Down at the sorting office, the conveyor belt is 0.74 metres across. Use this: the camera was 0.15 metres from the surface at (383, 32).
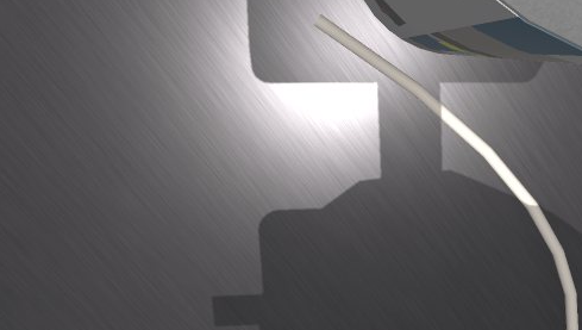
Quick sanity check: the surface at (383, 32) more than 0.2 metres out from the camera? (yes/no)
No.

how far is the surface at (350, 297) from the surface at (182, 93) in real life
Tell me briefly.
I get 0.09 metres.

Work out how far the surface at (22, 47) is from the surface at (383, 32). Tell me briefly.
0.11 metres

